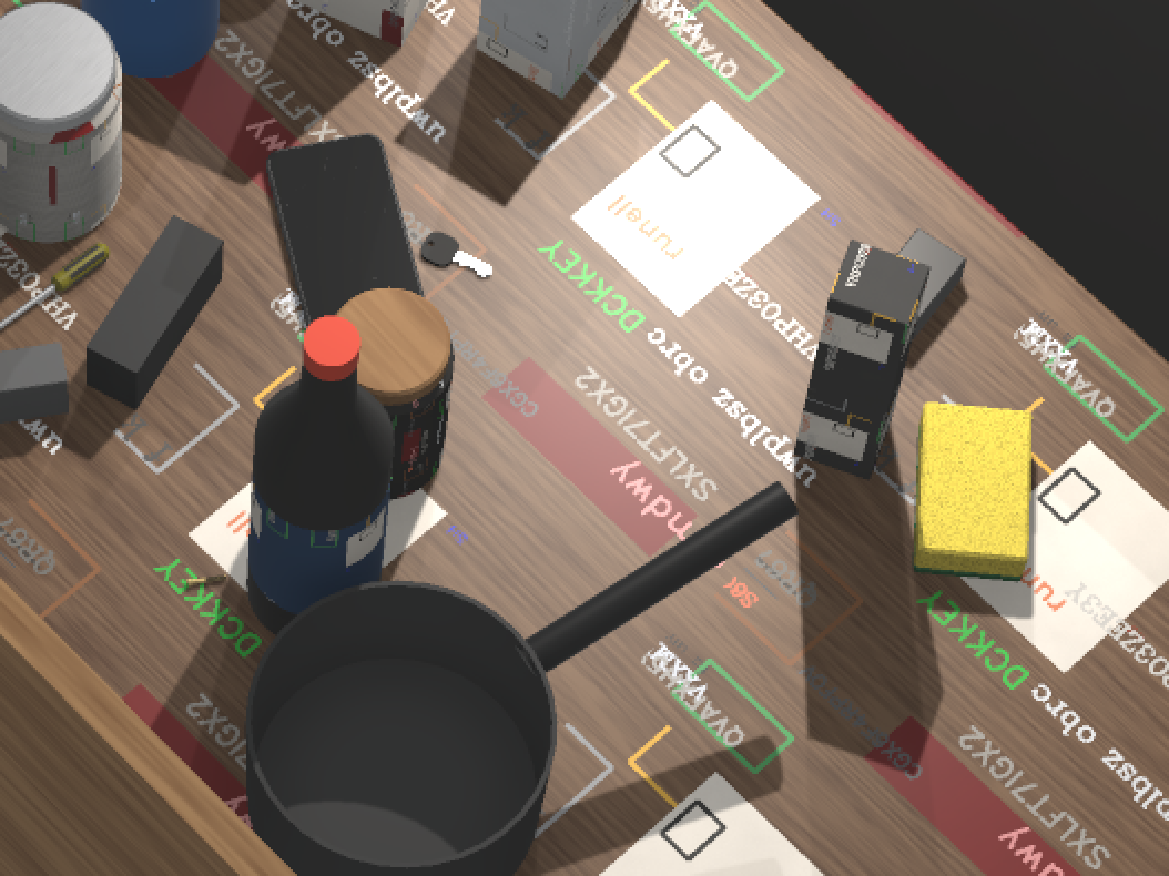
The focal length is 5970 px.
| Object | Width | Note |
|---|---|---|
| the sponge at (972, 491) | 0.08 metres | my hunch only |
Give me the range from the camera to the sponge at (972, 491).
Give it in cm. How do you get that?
Physical span ≈ 6.3 cm
Opposite edges: (918, 489), (1028, 493)
Span in pixels = √((1028 - 918)² + (493 - 489)²) = 110 px
Distance = focal length × physical span / span in pixels = 5970 × 6.3 / 110 = 341.9 cm
